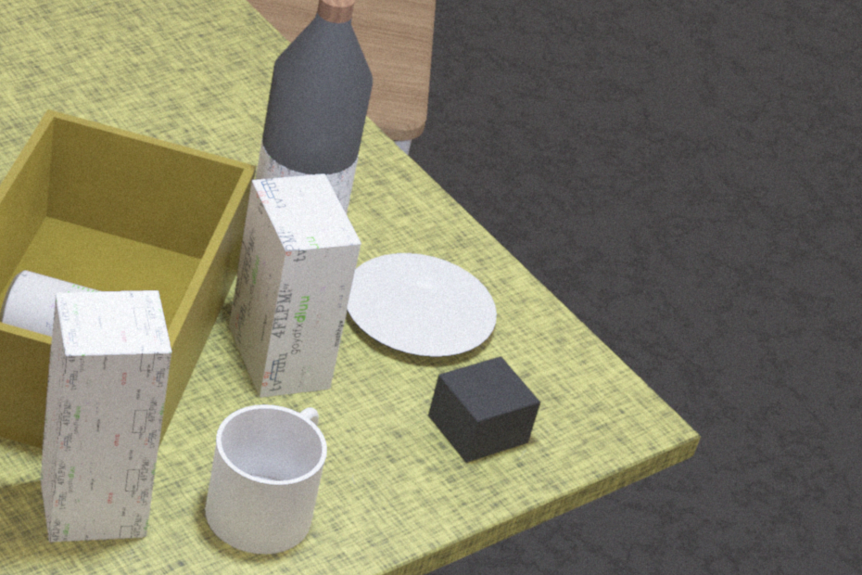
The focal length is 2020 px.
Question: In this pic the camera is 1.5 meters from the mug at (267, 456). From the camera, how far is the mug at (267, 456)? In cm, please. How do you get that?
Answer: Depth ≈ 150.0 cm (your figure)
So the depth is 150.0 cm.
